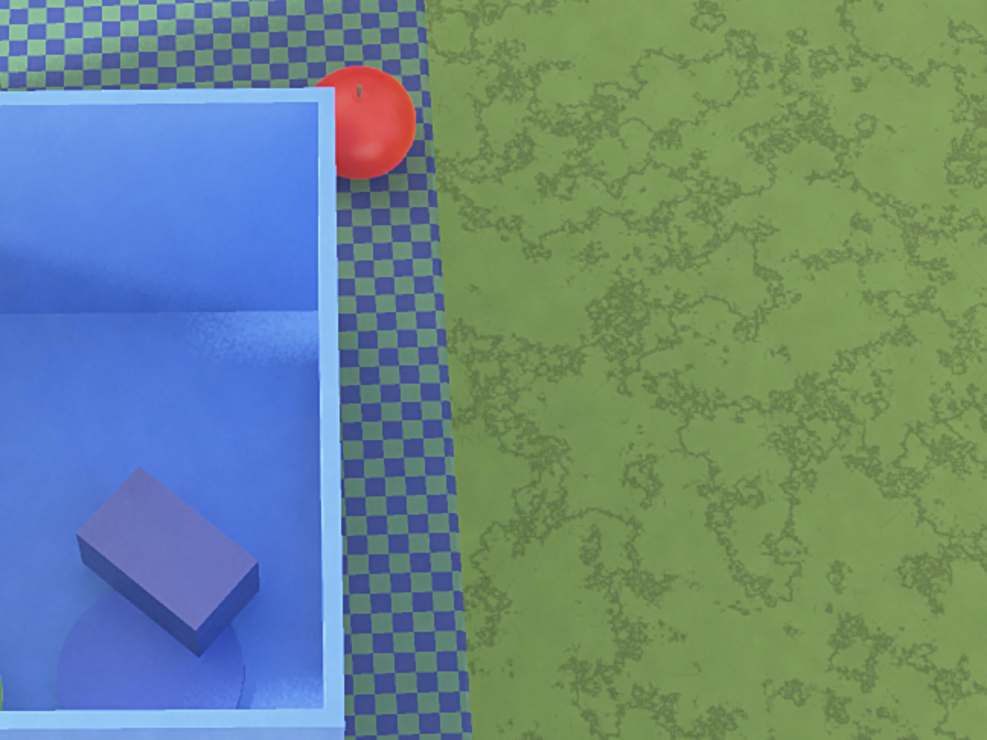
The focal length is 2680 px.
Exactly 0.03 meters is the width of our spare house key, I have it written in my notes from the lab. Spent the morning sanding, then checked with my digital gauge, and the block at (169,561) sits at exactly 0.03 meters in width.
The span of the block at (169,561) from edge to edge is 0.03 meters.
